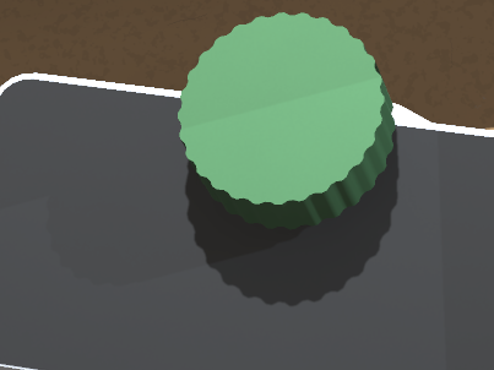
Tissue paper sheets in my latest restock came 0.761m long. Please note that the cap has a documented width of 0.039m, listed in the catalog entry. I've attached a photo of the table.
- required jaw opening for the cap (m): 0.039
